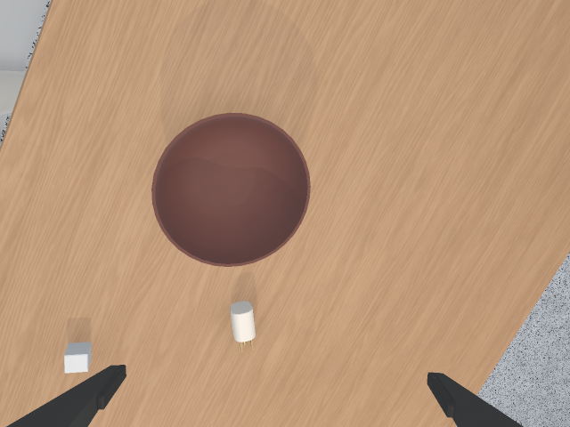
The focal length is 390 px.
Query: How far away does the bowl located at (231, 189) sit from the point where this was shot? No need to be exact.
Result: I'd estimate 41 centimetres.
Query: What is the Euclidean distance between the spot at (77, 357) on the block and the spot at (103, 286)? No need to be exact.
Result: Looks like 8 centimetres.
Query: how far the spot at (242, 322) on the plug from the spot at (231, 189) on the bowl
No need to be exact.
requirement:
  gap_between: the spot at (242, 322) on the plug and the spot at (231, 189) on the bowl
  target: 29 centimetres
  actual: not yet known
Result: 15 centimetres or so.
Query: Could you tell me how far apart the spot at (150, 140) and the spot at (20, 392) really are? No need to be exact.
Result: It comes to 31 centimetres.
